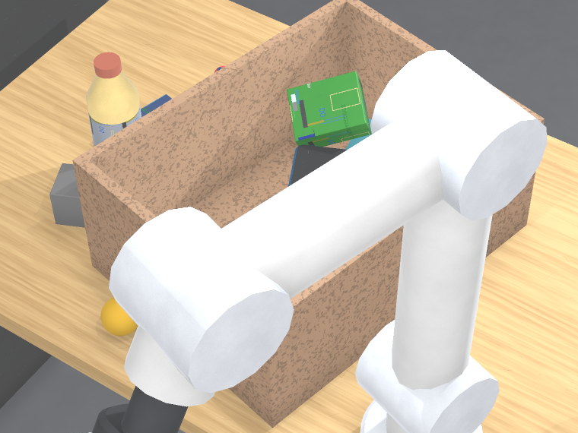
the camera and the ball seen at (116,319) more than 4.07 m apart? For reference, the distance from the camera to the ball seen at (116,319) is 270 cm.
No.

